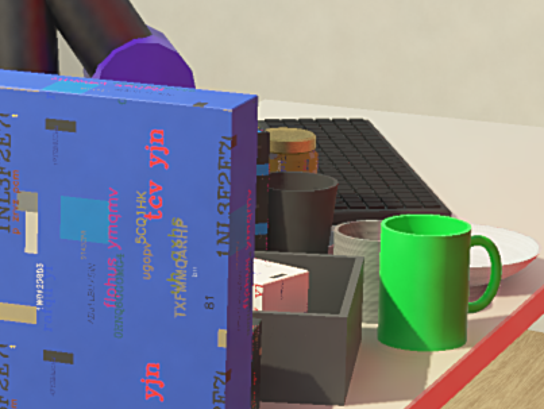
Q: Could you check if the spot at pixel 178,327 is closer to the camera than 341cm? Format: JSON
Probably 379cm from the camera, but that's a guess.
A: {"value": true}
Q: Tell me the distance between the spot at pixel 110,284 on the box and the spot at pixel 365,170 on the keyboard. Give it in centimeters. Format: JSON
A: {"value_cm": 104}
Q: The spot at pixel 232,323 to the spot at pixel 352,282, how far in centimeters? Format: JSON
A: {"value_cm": 37}
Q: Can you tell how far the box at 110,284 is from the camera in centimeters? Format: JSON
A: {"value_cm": 242}
